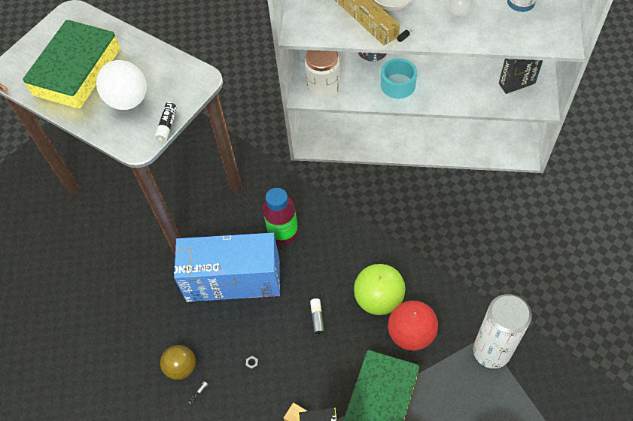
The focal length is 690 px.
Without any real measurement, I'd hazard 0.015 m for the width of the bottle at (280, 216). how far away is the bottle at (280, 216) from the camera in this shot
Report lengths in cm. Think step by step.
True span: about 4.4 cm
Edges: (265, 219), (295, 213)
Apparent span = sqrt((295 - 265)^2 + (219 - 213)^2) = 31 px
Distance = focal length * true span / apparent span = 690 * 4.4 / 31 = 97.9 cm
